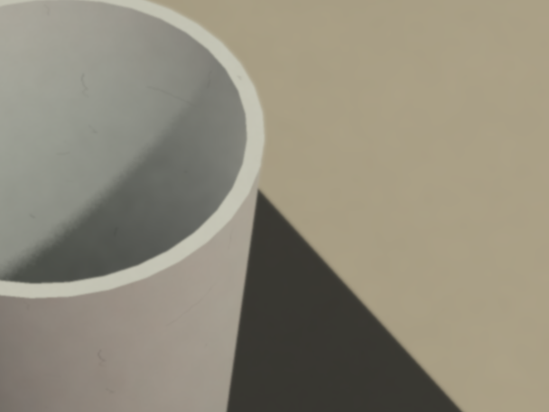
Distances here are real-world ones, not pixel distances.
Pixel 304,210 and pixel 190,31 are 1.003 m apart.
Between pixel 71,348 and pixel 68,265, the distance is 0.08 m.
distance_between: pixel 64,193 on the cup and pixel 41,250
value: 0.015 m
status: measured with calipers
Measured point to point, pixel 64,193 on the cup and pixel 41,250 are 0.015 m apart.
